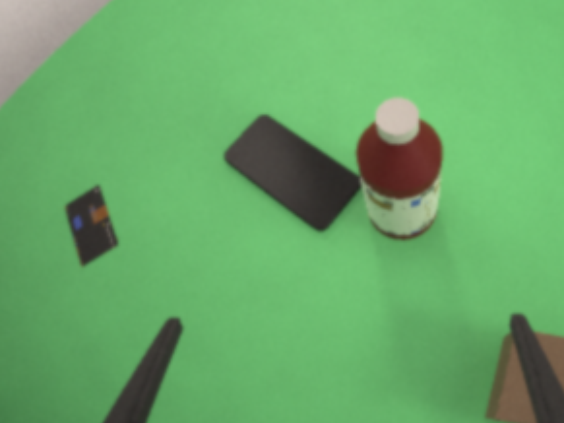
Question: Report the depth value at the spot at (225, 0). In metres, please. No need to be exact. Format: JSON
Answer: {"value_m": 0.65}

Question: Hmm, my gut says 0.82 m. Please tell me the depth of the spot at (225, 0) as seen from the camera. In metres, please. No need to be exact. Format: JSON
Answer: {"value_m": 0.65}

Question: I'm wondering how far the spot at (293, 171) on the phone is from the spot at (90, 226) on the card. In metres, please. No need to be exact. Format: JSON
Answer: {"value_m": 0.25}

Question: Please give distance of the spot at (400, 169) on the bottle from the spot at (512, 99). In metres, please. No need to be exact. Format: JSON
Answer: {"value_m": 0.23}

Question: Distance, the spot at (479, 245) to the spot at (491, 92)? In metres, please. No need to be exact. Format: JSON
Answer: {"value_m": 0.18}

